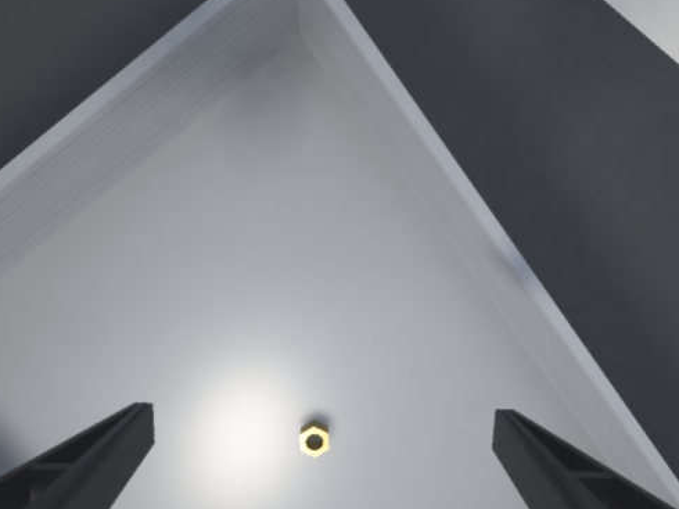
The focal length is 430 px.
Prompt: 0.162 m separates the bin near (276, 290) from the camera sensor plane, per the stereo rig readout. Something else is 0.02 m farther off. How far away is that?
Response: 0.182 m

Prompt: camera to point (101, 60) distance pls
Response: 0.15 m

